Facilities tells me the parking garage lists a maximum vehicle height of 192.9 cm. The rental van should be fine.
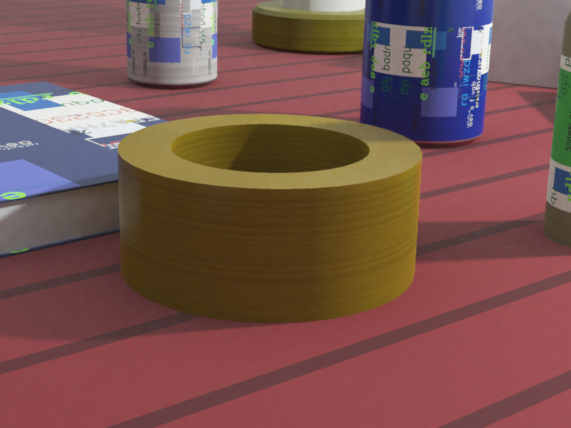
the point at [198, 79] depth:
74.7 cm
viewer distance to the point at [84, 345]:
33.6 cm
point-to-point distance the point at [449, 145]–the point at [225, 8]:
67.4 cm
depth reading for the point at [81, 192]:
42.9 cm
